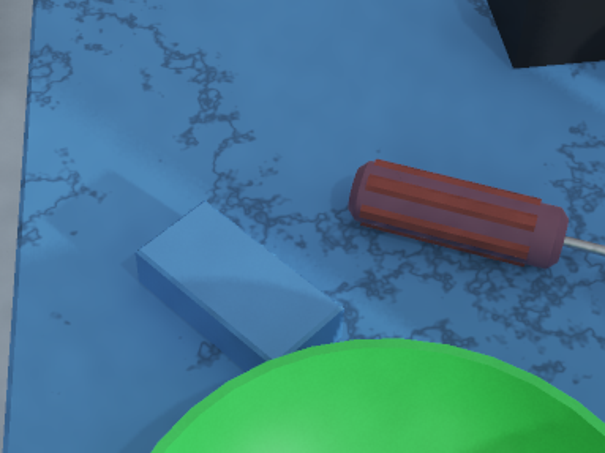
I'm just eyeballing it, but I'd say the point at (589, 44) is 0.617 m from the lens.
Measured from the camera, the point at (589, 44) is 0.451 m away.
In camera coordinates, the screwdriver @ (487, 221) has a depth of 0.383 m.
